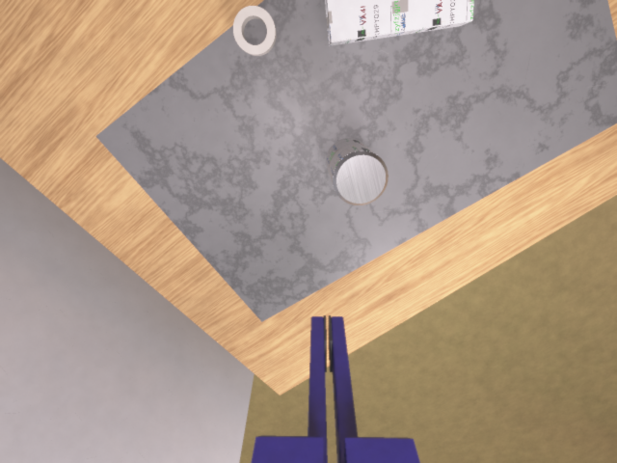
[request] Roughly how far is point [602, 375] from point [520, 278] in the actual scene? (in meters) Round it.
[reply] That's roughly 0.87 metres.
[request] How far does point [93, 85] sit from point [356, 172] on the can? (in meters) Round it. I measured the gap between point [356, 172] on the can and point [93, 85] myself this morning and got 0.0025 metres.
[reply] That 0.0025 metres doesn't fit this picture. I'd estimate 0.38 metres.
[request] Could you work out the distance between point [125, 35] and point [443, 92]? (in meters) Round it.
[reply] 0.43 metres or so.
